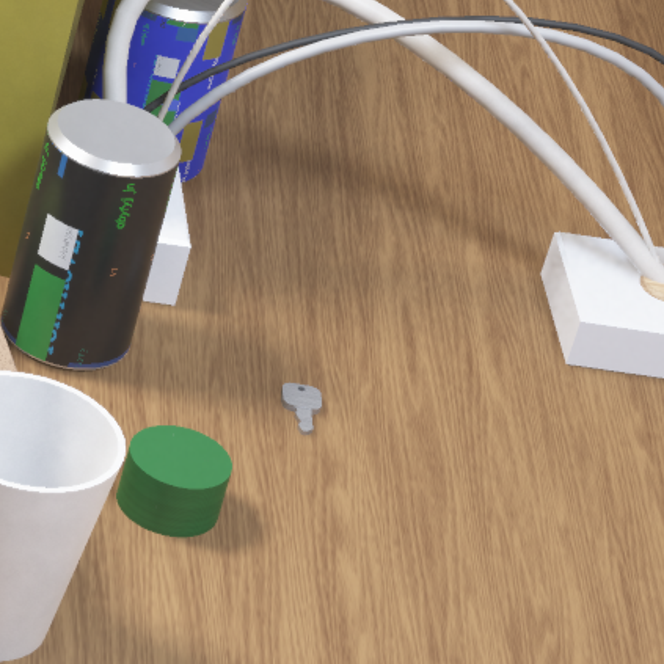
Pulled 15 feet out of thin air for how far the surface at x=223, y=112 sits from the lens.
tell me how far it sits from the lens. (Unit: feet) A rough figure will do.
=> Around 7 feet.
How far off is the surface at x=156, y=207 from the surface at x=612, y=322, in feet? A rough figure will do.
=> They're about 1 foot apart.
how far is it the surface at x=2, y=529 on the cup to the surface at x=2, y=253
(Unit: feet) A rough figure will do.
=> The distance is about 1 foot.
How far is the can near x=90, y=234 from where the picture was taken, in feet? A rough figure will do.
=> Roughly 6 feet.
